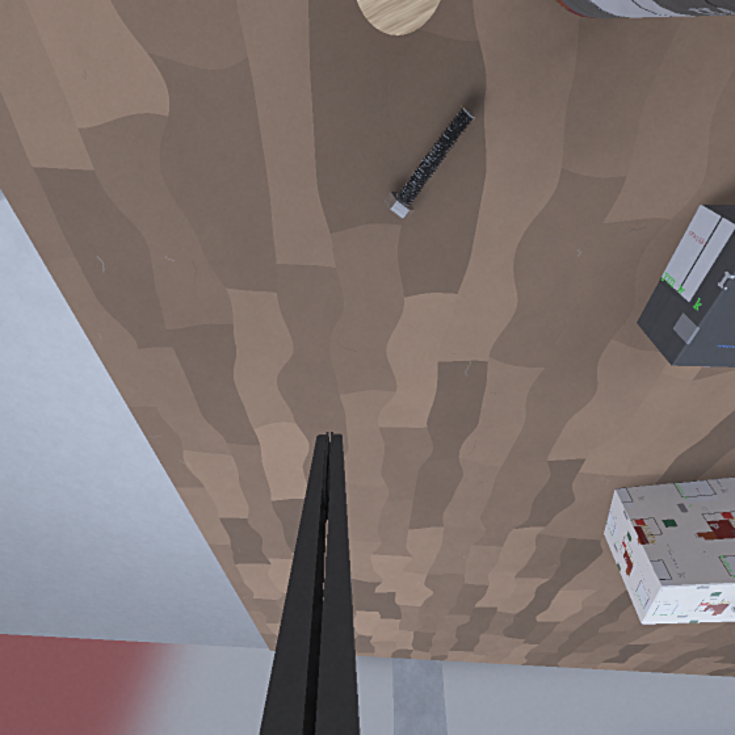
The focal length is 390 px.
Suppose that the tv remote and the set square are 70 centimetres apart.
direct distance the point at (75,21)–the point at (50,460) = 221.9 centimetres
